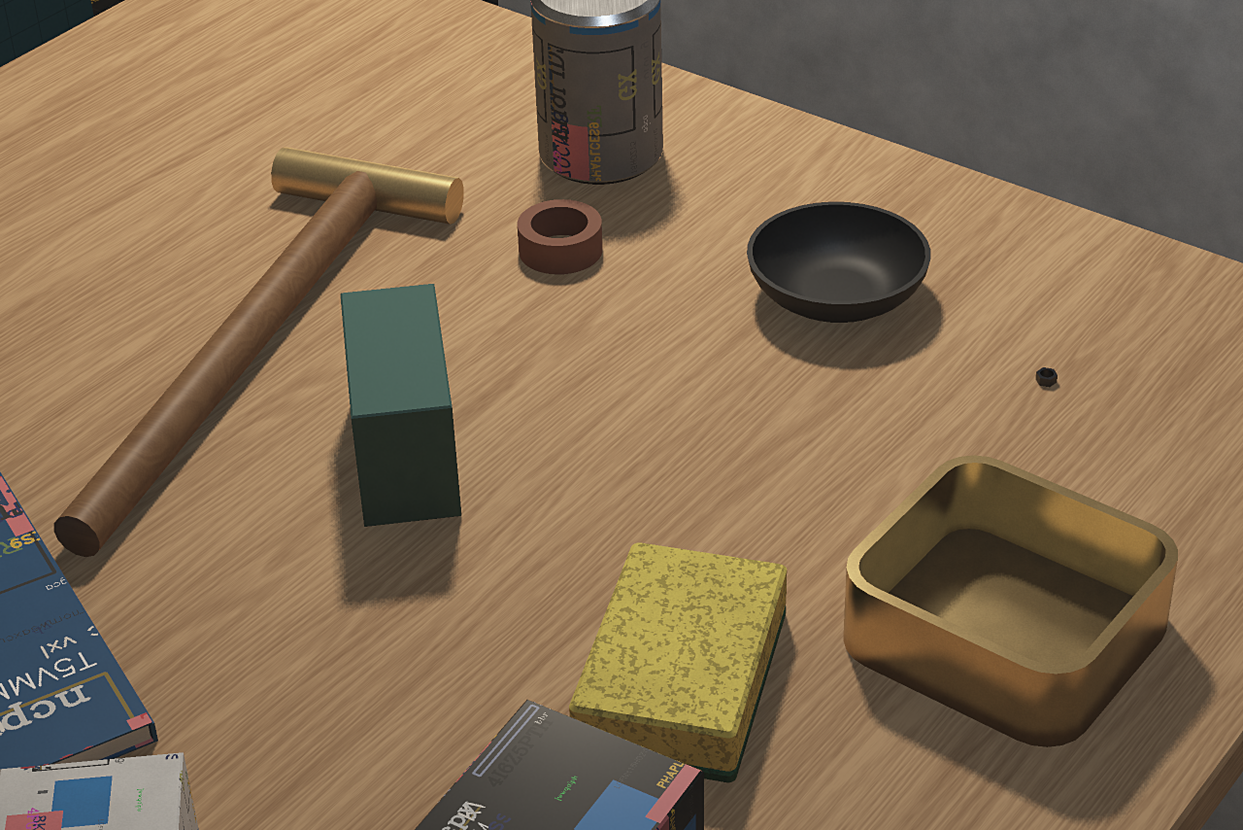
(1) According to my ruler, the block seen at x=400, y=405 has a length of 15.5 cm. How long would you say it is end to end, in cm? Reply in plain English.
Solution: 15.5 cm.
